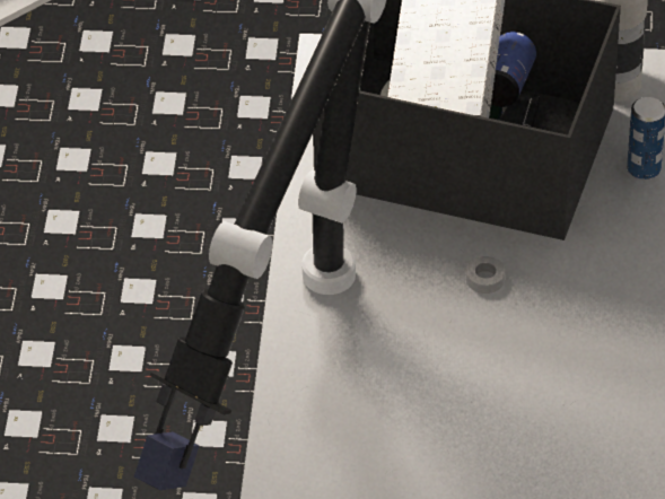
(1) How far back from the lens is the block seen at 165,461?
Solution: 438 cm
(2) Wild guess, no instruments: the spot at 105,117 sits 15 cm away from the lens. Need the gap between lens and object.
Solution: 618 cm
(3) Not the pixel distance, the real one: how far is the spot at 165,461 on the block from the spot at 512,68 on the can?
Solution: 91 cm
